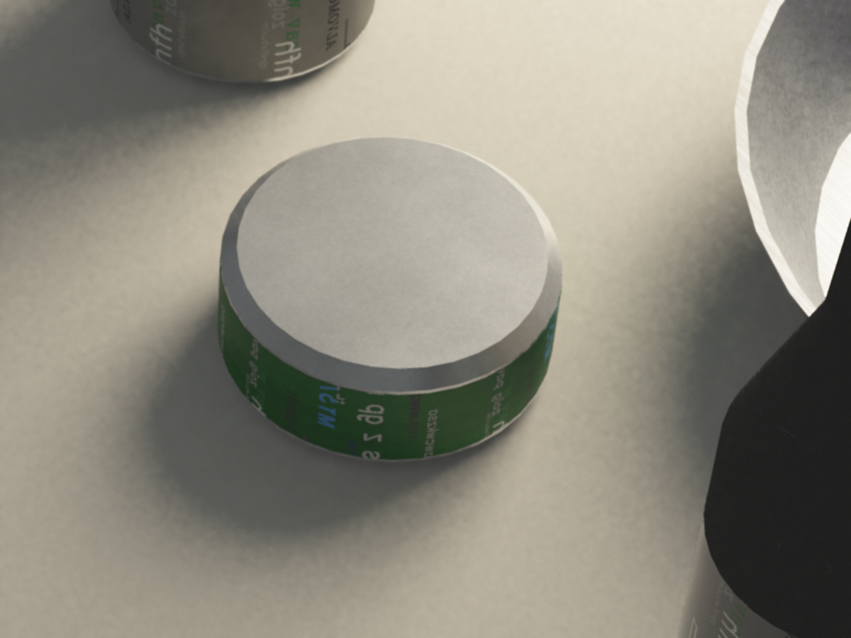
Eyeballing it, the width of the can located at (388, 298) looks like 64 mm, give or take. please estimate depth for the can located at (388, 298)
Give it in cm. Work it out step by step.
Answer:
Physical size: about 8.4 cm
Endpoints: (218, 286), (557, 312)
Size in the image = sqrt((557 - 218)^2 + (312 - 286)^2) = 340 px
Focal length: about 3460 px
Depth = focal length * physical size / size in the image = 3460 * 8.4 / 340 = 85.5 cm
